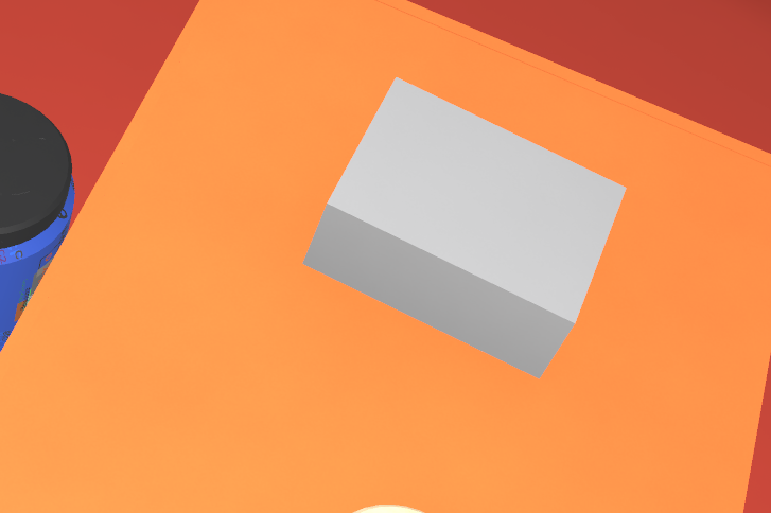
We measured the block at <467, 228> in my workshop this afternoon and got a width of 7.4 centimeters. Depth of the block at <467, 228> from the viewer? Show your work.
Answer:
Real size = 7.4 cm (from the question)
Opposite edges: (345, 169), (588, 286)
Size in the image = sqrt((588 - 345)**2 + (286 - 169)**2) = 270 px
Focal length ~ 1710 px
Distance = focal length * real size / size in the image = 1710 * 7.4 / 270 = 46.9 cm
